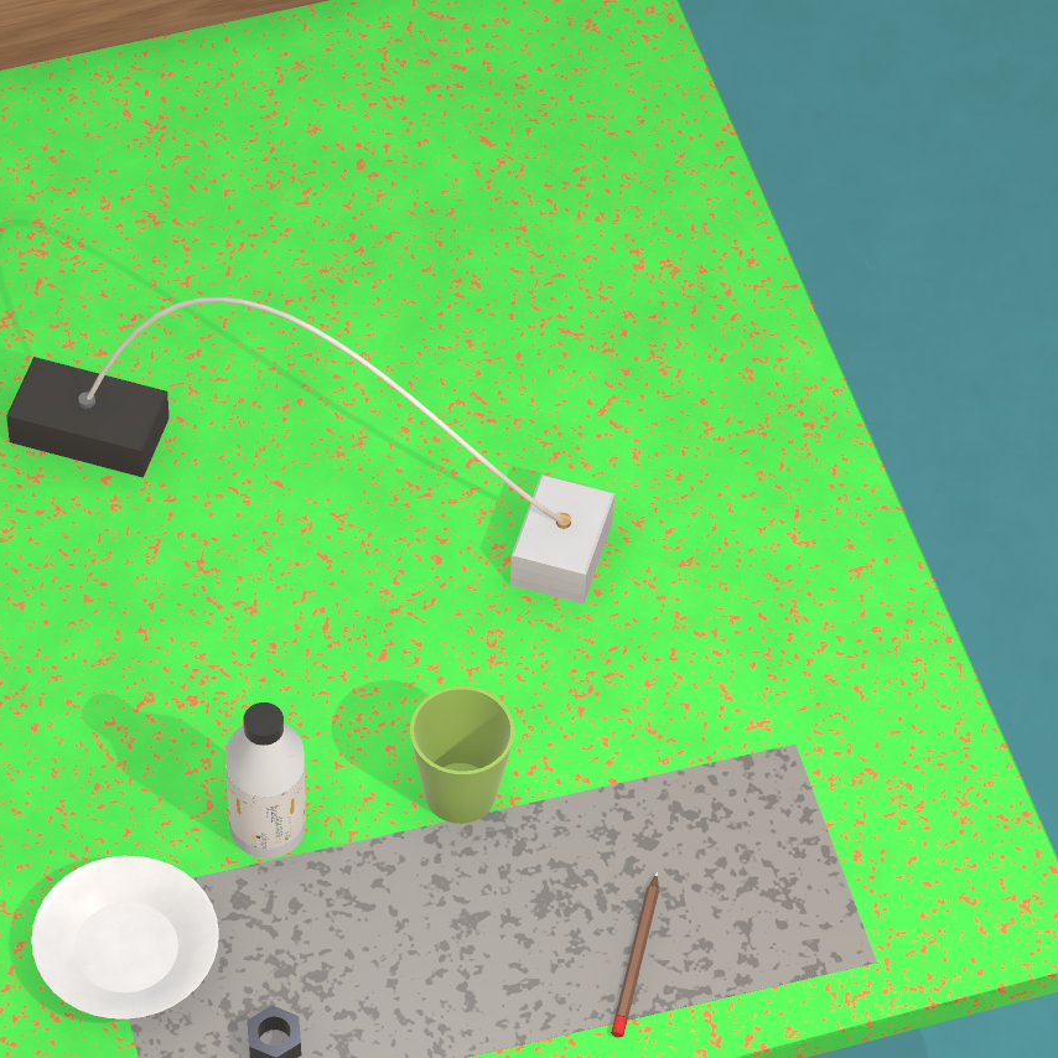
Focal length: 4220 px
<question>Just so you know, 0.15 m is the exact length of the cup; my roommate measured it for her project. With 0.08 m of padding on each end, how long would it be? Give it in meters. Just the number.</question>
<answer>0.31</answer>
